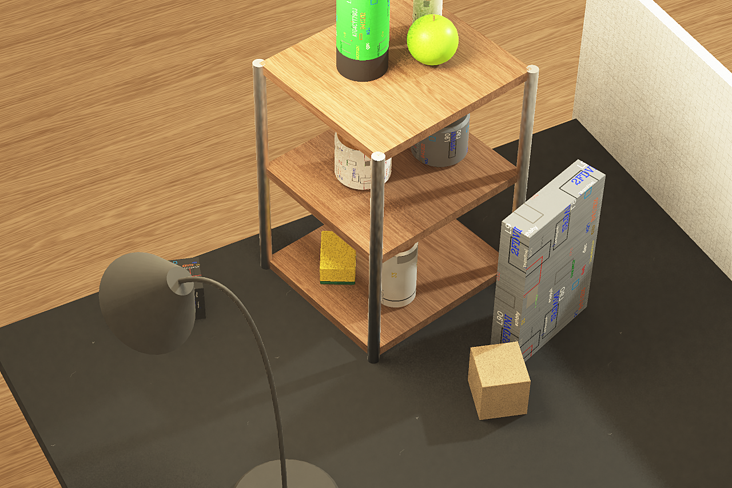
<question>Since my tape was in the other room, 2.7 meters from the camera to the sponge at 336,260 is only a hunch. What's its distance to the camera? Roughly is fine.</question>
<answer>about 2.8 meters</answer>
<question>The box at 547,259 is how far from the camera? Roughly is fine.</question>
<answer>about 2.6 meters</answer>
